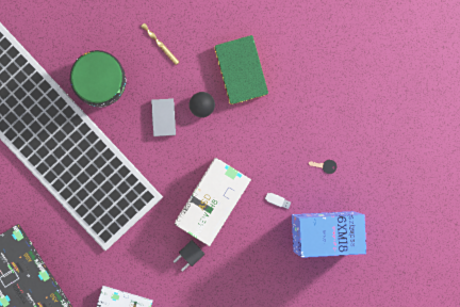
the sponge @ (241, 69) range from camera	2.91 meters
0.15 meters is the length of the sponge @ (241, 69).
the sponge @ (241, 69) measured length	0.15 meters
